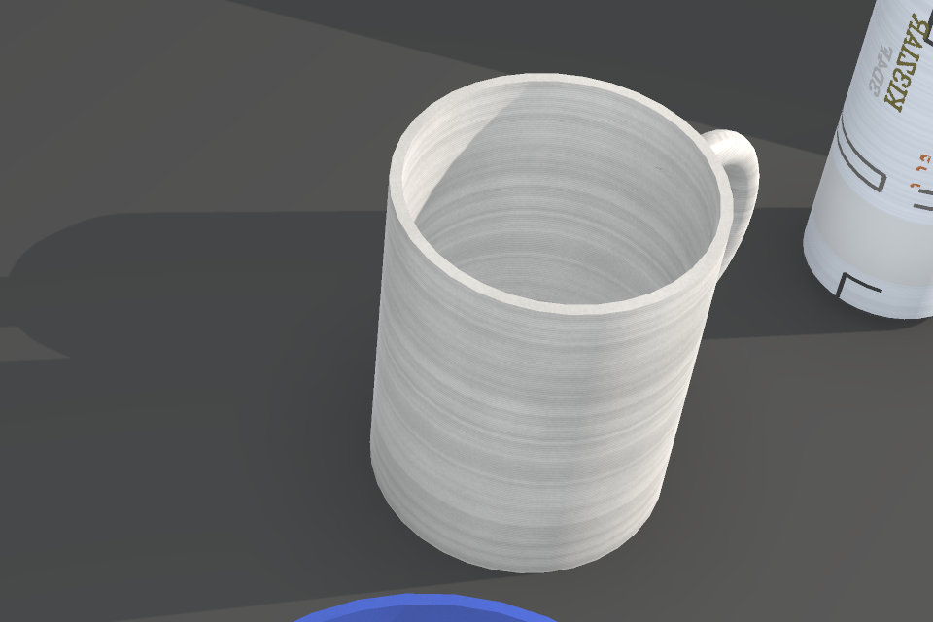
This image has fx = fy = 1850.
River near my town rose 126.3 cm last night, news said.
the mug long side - 13.1 cm
